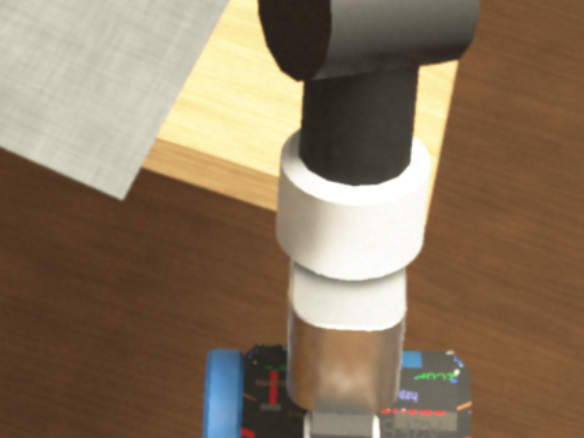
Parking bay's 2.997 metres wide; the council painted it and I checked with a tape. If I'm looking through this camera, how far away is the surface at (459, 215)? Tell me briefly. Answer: The surface at (459, 215) is at a depth of 2.623 metres.
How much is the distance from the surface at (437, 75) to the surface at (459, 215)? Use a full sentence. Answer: In the real scene, the surface at (437, 75) and the surface at (459, 215) are separated by 0.887 metres, point to point.
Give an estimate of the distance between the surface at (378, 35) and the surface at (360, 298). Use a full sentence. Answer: In the real scene, the surface at (378, 35) and the surface at (360, 298) are separated by 0.114 metres, point to point.
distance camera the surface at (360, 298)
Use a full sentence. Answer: Along the camera's viewing axis, the surface at (360, 298) is 1.116 metres out.
